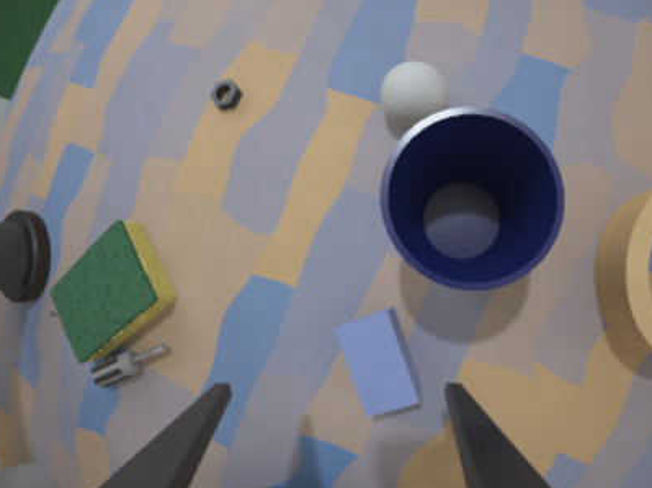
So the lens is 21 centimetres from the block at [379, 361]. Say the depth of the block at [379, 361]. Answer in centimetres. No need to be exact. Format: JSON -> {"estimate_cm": 21}
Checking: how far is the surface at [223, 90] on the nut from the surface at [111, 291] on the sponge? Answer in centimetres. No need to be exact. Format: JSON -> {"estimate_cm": 16}
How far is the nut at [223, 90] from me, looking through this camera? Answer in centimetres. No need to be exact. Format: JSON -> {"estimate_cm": 28}
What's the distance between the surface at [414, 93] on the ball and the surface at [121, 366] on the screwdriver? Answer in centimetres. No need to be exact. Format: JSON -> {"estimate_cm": 27}
